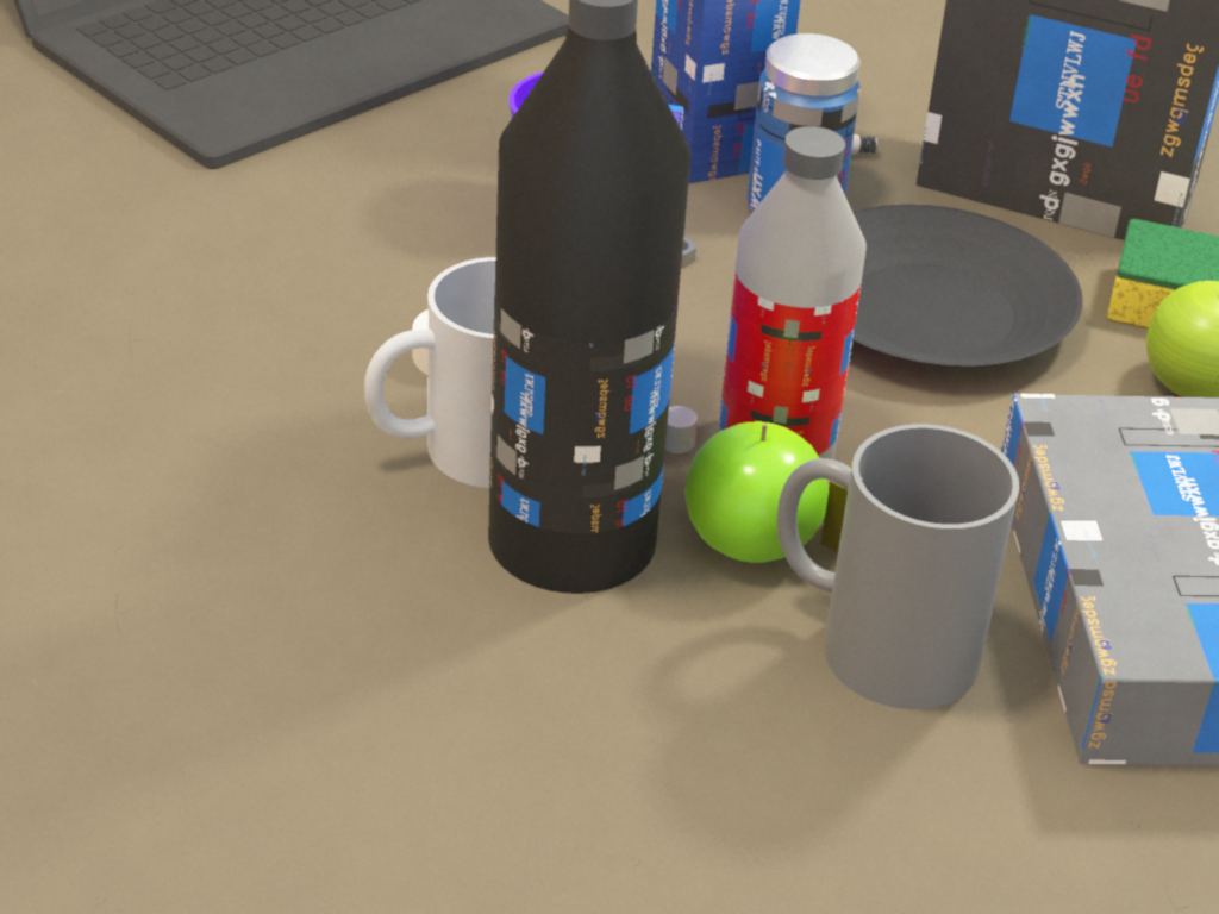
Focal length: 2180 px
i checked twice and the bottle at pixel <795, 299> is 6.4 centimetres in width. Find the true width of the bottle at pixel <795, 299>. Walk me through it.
Real span = 6.4 cm (from the question)
There's nothing to calculate: the width is 6.4 cm.
